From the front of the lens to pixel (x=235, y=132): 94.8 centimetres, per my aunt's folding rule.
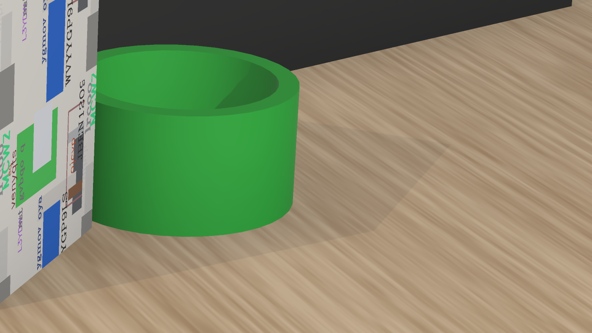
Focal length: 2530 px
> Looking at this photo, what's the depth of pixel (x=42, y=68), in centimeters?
~88.6 centimetres
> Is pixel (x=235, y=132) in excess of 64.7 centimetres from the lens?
yep
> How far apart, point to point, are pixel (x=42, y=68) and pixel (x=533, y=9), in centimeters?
~44.5 centimetres
